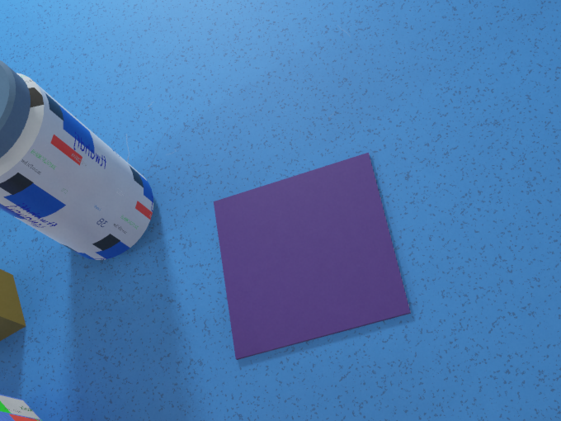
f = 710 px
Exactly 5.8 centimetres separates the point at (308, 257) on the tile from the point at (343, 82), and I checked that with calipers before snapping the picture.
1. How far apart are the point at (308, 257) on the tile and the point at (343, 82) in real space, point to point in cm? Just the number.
5.8
